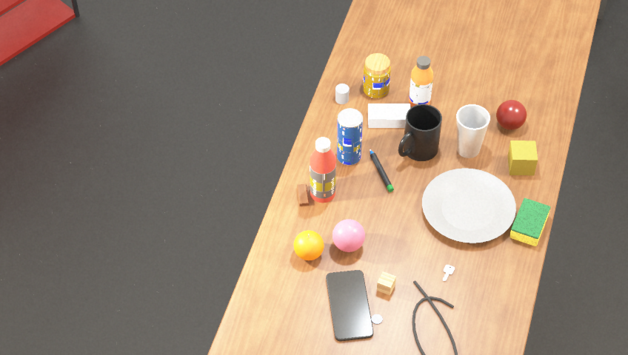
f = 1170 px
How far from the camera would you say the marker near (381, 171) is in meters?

2.51 m.

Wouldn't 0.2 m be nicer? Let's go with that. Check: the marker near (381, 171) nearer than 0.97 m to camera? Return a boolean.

False

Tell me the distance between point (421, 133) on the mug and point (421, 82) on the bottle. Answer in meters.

0.15 m.

